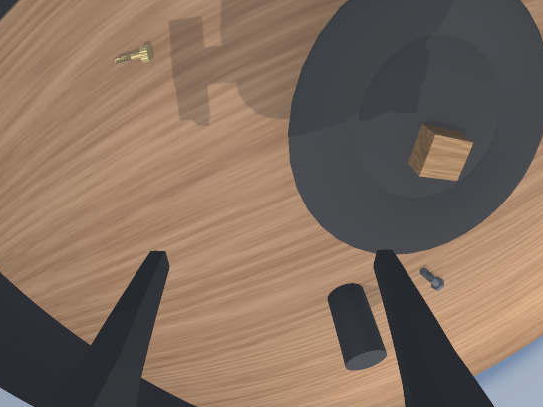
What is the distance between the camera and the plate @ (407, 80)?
17 centimetres
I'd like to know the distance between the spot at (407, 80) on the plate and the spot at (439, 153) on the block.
5 centimetres
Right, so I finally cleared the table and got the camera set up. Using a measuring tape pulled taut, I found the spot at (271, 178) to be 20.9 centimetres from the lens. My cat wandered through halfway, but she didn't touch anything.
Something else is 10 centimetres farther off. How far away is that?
30.9 centimetres
